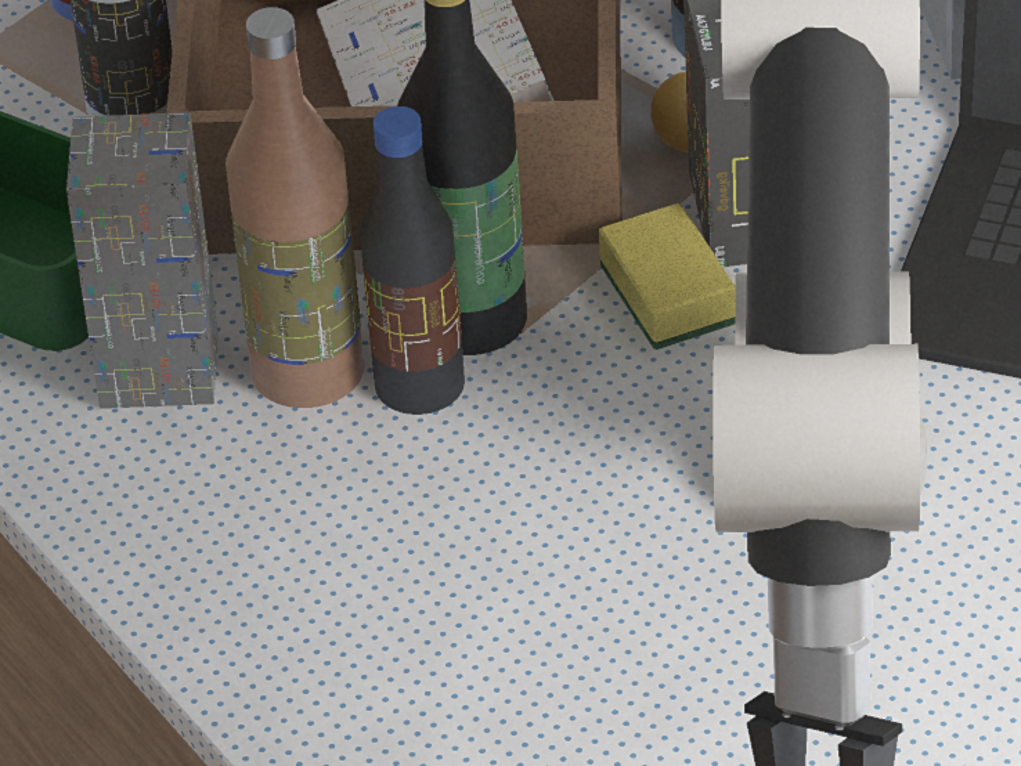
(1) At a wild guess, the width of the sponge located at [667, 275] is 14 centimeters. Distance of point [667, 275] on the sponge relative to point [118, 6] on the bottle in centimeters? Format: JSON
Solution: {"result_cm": 43}
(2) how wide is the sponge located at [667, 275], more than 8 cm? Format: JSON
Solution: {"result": false}
